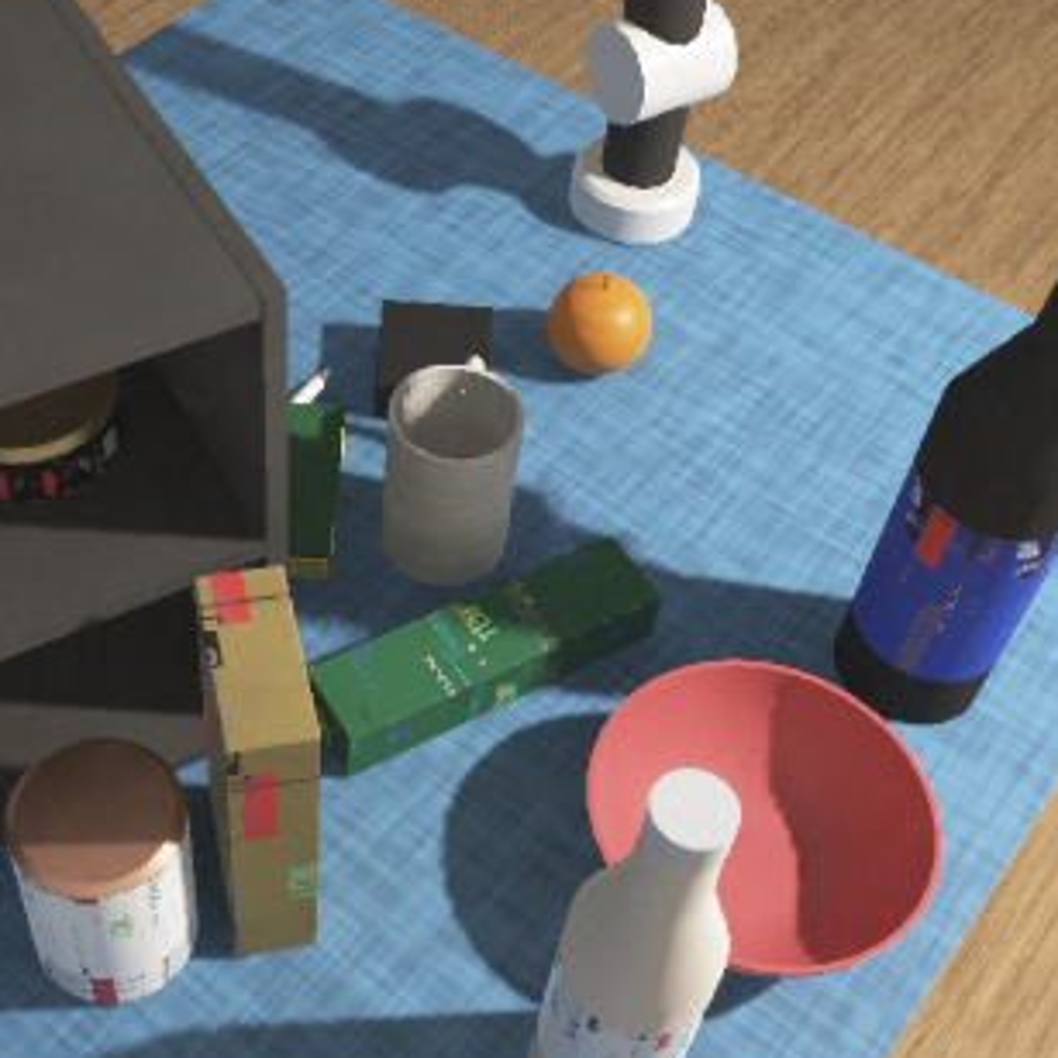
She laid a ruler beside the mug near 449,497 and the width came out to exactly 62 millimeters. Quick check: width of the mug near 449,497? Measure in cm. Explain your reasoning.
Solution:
Physical size = 6.2 cm (as stated)
Answer: 6.2 cm
